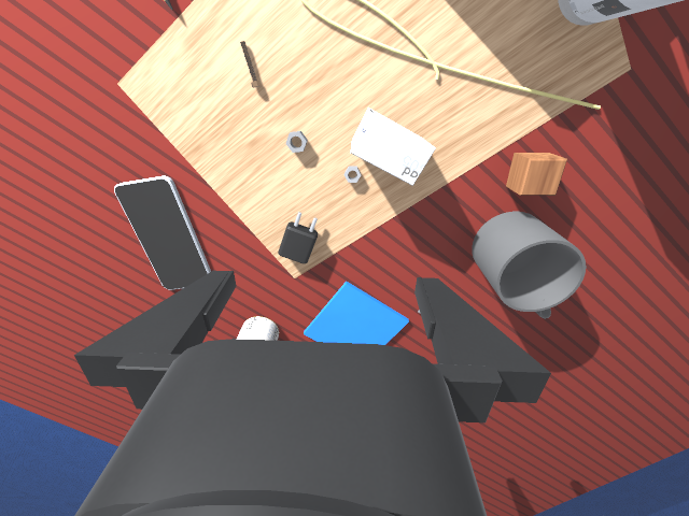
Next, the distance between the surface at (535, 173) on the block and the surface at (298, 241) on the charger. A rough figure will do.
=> about 26 centimeters
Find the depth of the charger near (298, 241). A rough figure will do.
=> about 37 centimeters
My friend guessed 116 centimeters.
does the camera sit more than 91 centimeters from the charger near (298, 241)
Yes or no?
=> no
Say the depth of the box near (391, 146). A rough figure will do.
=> about 28 centimeters
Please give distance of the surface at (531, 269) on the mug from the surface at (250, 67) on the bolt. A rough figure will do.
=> about 38 centimeters
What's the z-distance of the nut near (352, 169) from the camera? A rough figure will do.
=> about 34 centimeters
